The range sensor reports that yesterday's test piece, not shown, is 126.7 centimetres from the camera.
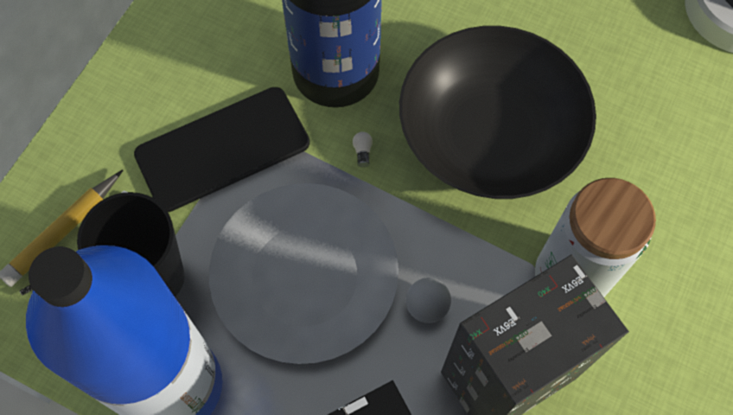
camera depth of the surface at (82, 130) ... 85.9 centimetres.
